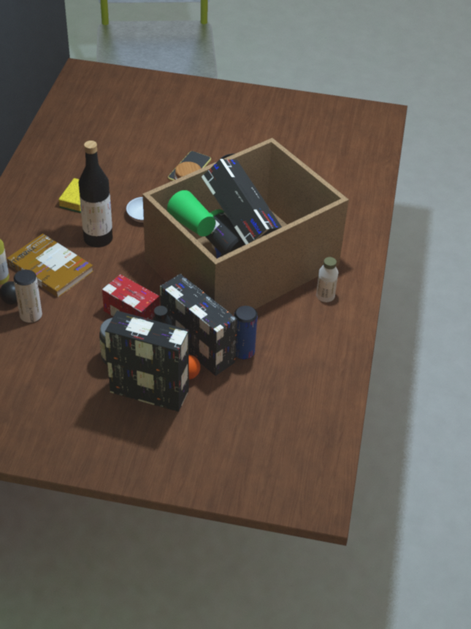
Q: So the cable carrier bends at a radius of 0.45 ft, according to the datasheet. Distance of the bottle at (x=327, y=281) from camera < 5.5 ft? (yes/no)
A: no
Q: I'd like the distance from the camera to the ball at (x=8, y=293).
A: 8.1 ft
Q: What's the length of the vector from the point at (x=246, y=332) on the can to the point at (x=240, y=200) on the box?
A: 1 ft
